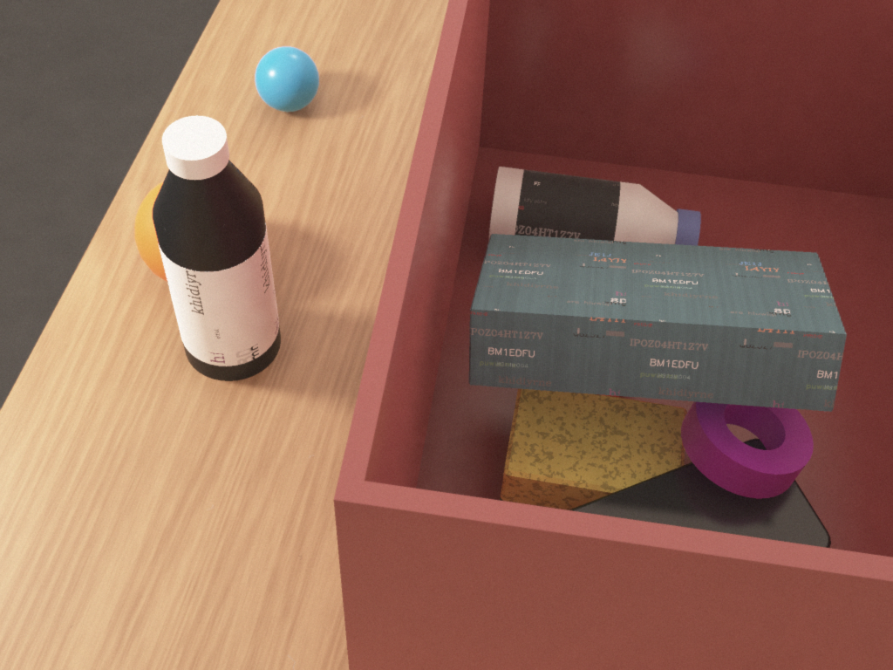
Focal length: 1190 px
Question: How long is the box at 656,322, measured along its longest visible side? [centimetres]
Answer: 16.5 cm

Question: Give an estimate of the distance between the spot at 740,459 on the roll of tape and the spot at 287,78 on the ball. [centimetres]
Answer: 39.6 cm

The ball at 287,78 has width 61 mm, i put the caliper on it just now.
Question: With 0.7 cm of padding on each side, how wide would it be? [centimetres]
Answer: 7.5 cm

